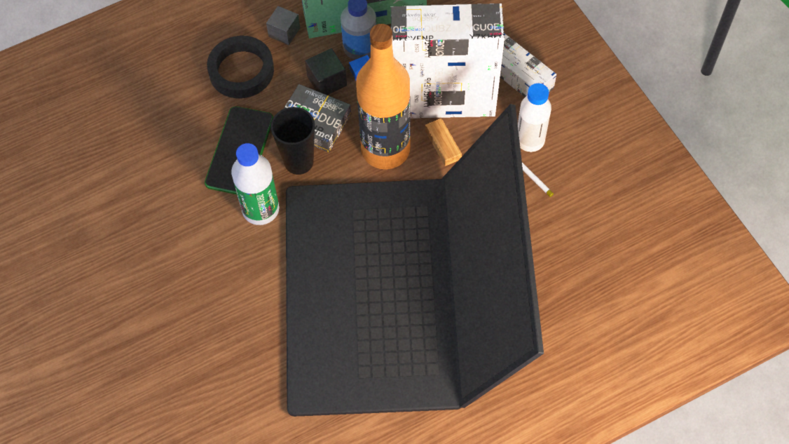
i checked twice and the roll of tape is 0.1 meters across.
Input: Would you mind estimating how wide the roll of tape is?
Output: 0.1 meters
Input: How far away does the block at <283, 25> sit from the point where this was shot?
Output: 1.82 meters
